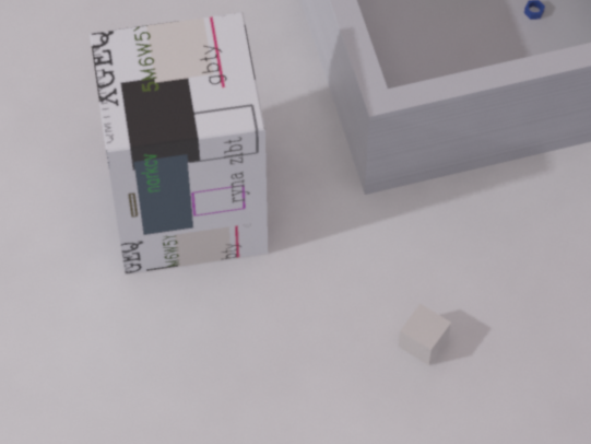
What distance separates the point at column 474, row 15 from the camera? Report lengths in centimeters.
That's 107.7 cm.
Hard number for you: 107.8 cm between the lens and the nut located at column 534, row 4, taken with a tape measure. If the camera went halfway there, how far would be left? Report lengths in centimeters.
It works out to 53.9 cm.
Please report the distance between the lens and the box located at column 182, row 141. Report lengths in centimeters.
Depth: 90.3 cm.
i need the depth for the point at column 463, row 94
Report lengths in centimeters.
It's 96.7 cm away.
